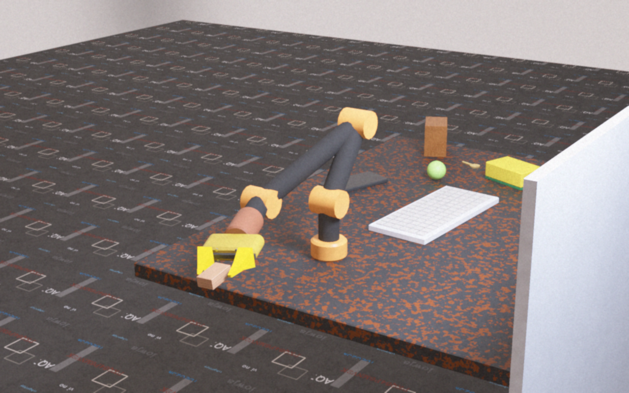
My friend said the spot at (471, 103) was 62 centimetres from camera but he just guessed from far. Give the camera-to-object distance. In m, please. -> Its depth is about 5.69 m.
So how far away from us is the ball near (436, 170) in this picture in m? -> Estimated at 2.3 m.
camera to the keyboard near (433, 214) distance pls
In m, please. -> Approximately 2.06 m.
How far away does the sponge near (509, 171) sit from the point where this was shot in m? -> 2.26 m or so.
